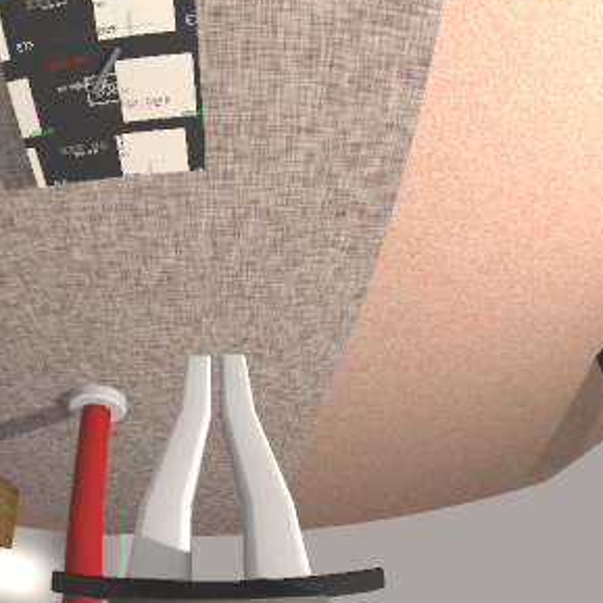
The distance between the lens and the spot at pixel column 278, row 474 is 4.3 in.
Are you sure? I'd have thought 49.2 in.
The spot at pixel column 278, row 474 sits 4.3 in from the camera.
